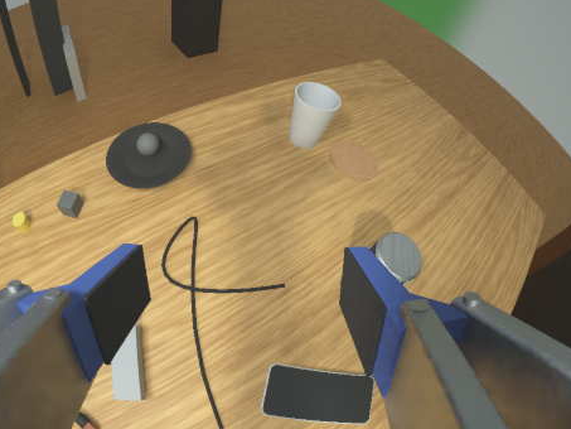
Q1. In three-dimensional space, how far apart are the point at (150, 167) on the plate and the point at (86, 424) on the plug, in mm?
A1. 404 millimetres

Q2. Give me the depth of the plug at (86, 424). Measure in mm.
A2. 242 millimetres

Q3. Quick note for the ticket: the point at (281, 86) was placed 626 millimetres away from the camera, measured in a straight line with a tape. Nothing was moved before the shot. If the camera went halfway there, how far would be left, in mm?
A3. 313 millimetres

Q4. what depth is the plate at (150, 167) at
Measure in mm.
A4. 438 millimetres

